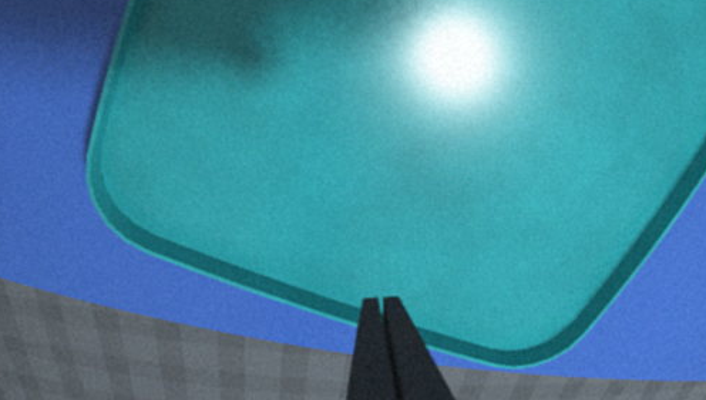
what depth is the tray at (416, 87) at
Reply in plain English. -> Somewhere near 20.5 cm.
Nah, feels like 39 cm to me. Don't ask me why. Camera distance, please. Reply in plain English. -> 20.5 cm.
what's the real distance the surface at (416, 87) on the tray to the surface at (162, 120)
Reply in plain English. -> 10.2 cm
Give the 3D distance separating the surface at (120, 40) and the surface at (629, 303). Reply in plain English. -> Around 28.2 cm.
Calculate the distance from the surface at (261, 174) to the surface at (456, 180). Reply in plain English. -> roughly 8.2 cm
